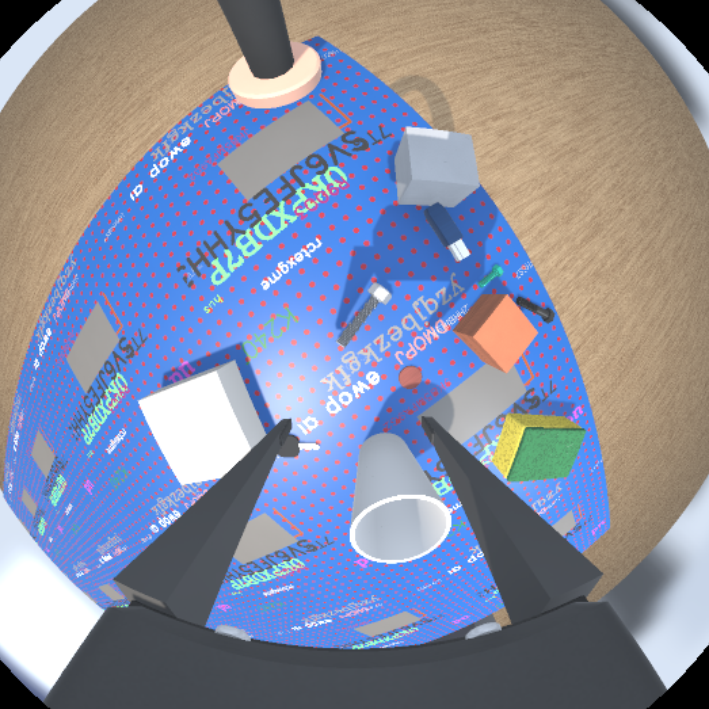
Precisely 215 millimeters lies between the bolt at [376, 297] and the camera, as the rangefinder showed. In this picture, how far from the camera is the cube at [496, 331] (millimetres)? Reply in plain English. The cube at [496, 331] sits 192 millimeters from the camera.
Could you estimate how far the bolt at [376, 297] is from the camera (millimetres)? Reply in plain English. The distance between the lens and the bolt at [376, 297] is 215 millimeters.
